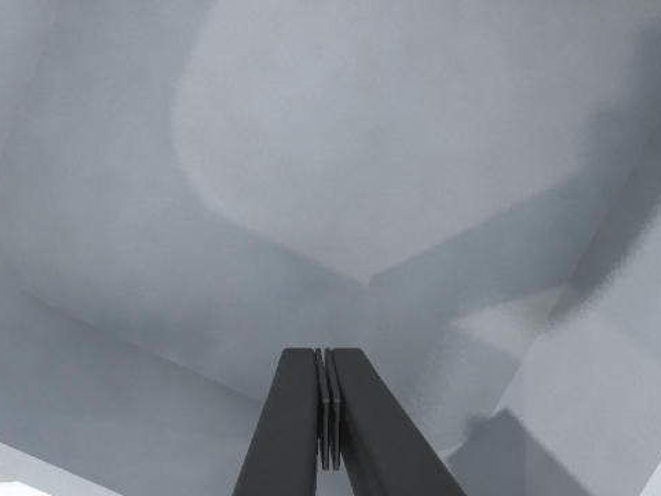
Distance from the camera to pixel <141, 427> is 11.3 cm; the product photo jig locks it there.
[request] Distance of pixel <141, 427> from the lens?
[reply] That's 11.3 cm.
